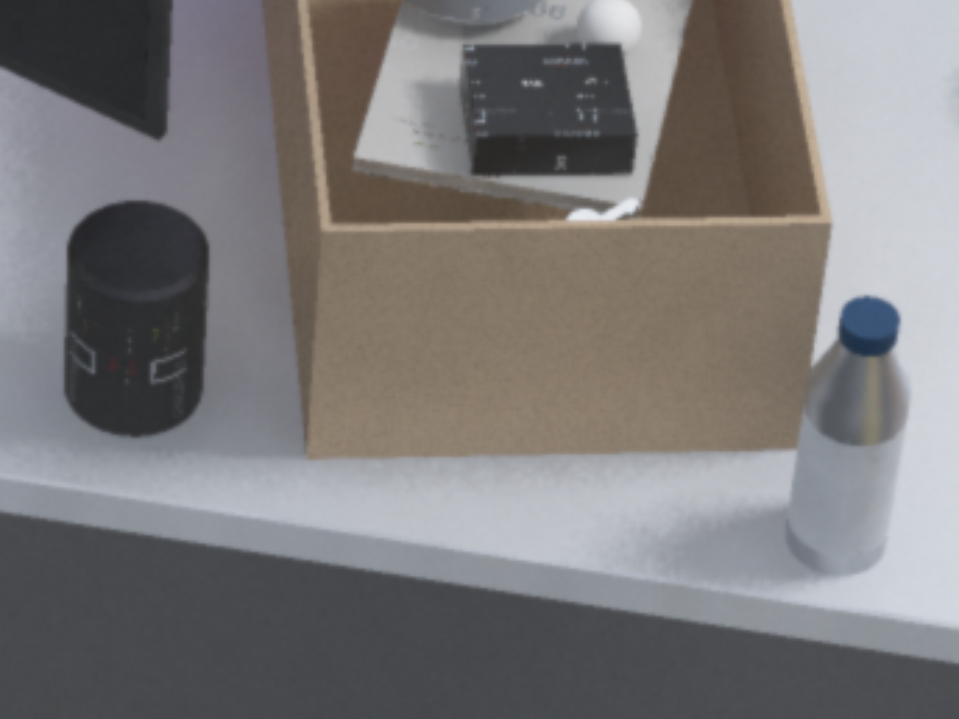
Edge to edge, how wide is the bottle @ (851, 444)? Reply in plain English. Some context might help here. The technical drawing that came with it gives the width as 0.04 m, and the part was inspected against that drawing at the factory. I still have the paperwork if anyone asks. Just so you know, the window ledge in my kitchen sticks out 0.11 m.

The bottle @ (851, 444) has a width of 0.04 m.

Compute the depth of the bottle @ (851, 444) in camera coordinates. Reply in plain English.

The distance between the lens and the bottle @ (851, 444) is 2.42 m.

